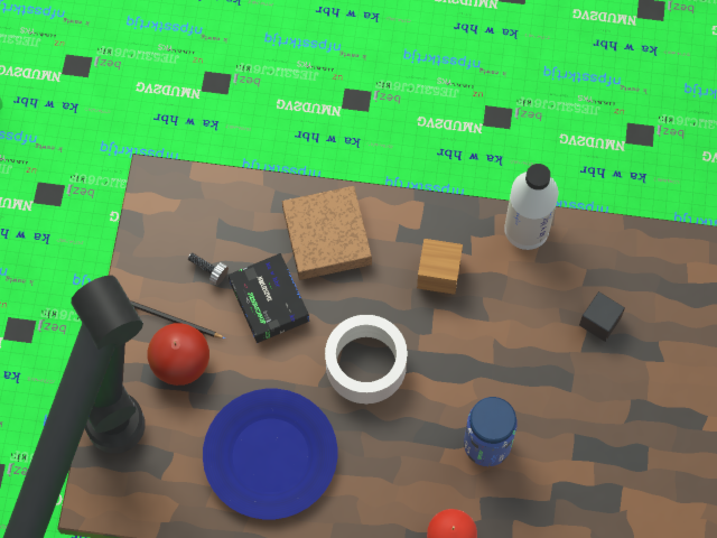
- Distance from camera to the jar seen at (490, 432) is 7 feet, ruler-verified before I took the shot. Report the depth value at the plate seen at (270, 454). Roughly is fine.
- Around 7 feet.
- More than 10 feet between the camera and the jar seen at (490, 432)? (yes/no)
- No.
